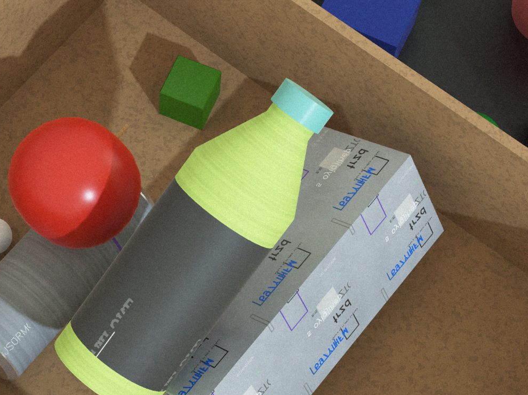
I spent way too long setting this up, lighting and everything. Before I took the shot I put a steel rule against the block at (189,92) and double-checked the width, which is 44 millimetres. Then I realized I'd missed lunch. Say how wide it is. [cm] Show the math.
Real span ≈ 4.4 cm (as stated)
So the width is 4.4 cm.
